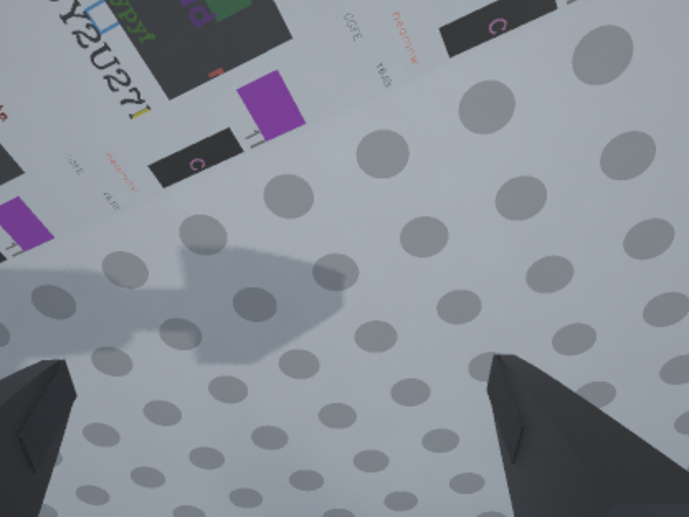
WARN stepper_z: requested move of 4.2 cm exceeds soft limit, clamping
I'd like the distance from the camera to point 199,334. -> 16.5 cm.
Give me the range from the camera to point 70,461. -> 20.3 cm.
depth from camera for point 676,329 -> 16 cm.
